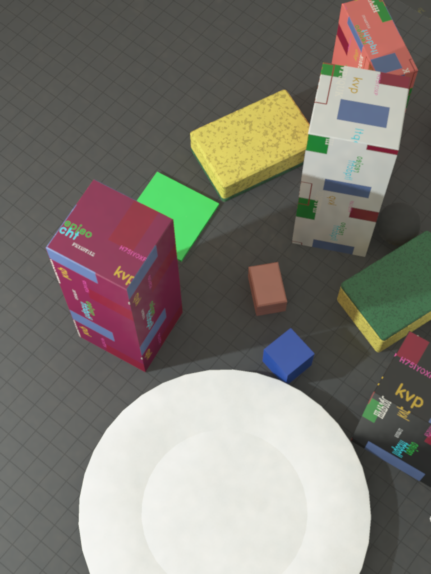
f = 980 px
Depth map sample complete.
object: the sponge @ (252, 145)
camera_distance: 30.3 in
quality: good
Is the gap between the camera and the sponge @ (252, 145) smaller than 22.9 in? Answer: No
